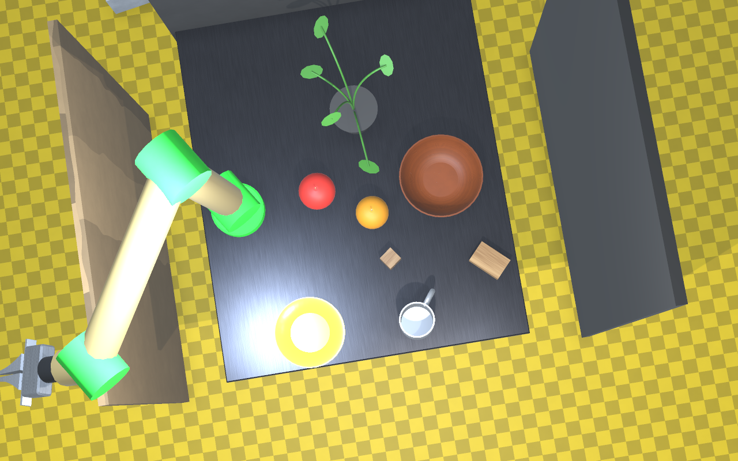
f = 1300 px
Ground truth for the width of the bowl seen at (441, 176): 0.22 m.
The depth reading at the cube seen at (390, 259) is 3.44 m.
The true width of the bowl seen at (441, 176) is 0.22 m.
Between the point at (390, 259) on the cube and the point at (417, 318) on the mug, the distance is 0.18 m.
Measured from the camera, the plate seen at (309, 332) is 3.45 m away.
